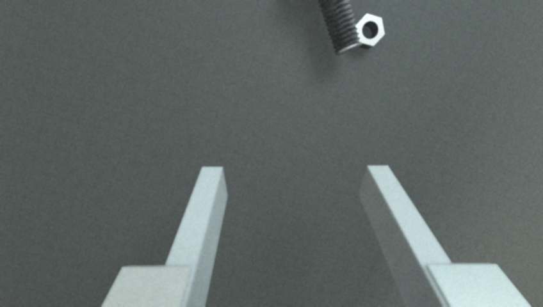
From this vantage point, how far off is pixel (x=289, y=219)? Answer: About 165 mm from the camera.
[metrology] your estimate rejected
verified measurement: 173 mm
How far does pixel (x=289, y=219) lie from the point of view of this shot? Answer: No need to estimate: it's 173 mm.
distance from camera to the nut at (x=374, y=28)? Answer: It's 150 mm away.
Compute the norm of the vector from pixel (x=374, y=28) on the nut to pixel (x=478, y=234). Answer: It comes to 178 mm.
